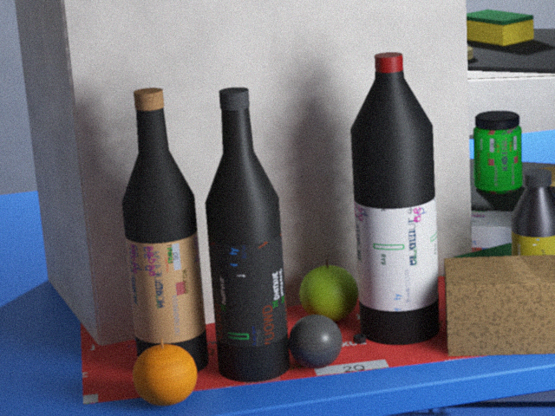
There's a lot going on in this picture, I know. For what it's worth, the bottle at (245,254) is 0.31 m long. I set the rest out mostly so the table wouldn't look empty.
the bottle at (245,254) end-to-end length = 0.31 m.
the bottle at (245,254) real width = 0.08 m.
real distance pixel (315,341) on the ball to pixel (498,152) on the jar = 0.65 m.
